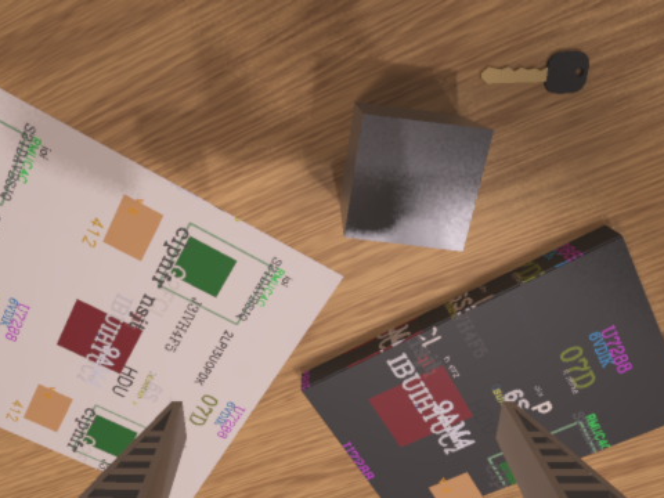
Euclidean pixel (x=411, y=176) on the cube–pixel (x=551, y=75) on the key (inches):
4
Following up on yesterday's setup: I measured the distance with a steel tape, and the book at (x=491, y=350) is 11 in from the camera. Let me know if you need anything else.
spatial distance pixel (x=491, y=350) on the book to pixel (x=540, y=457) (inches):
6
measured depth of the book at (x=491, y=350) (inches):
11
